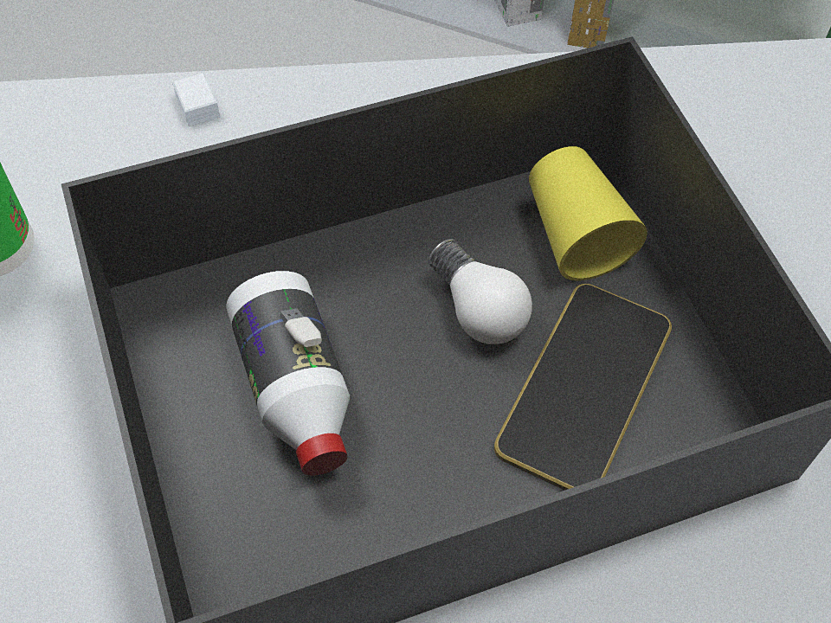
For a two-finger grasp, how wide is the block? ~0.028 metres
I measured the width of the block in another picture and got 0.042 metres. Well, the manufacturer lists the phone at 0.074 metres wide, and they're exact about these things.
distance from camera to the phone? ~0.741 metres
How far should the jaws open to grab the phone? 0.074 metres
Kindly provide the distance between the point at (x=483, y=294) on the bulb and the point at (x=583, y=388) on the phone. ~0.095 metres
